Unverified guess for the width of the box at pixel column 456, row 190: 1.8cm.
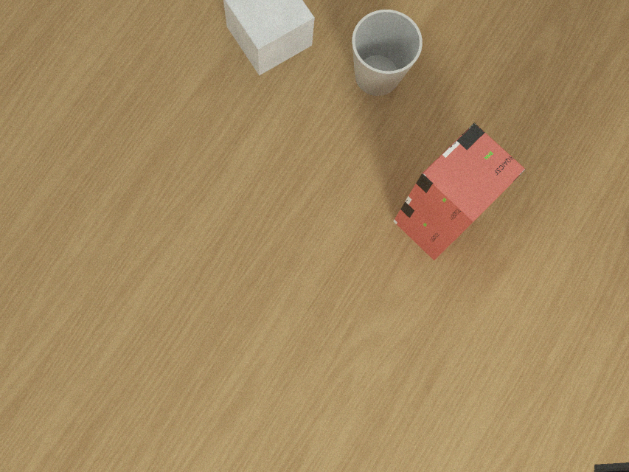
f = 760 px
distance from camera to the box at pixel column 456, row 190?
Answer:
Its depth is about 70cm.
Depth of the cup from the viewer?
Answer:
Estimated at 91.1cm.
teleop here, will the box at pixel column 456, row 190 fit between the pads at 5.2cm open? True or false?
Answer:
false
